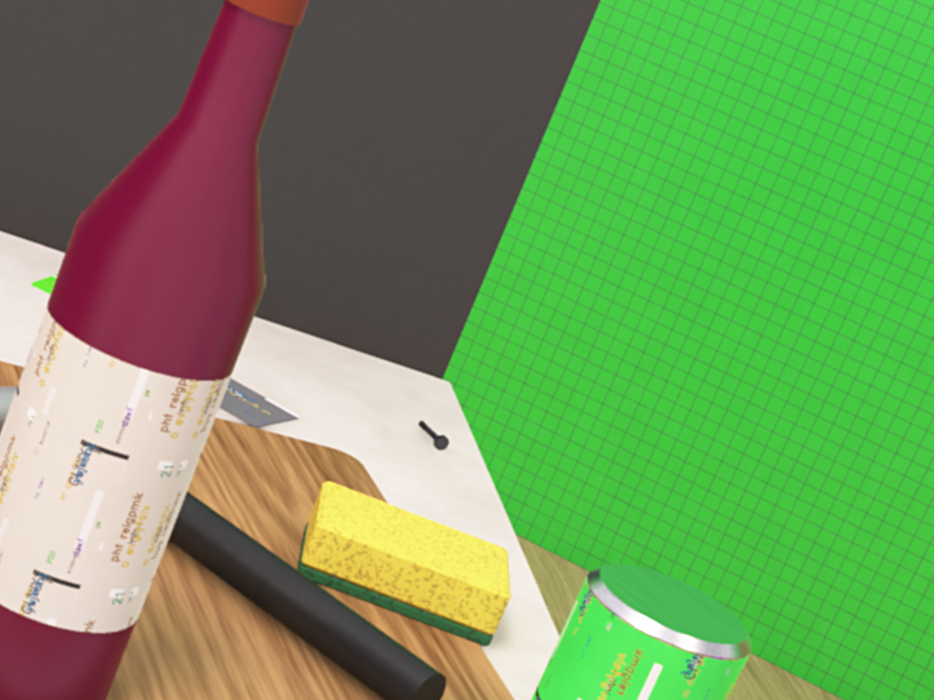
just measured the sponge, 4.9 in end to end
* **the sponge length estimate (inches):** 4.9
